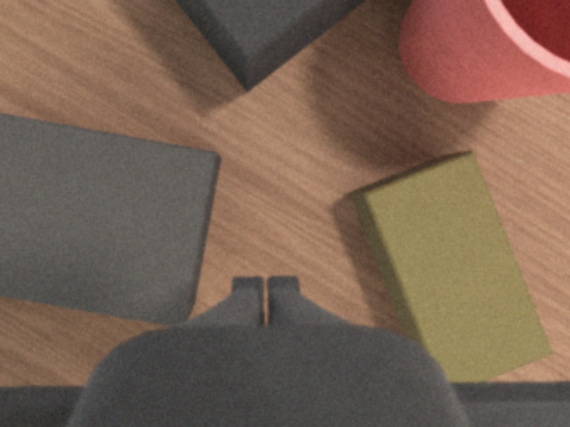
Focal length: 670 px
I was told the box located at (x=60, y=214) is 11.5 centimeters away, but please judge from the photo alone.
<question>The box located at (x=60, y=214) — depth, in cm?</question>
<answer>Roughly 21 centimeters.</answer>
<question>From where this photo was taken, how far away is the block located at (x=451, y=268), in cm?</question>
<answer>It's about 22.9 centimeters away.</answer>
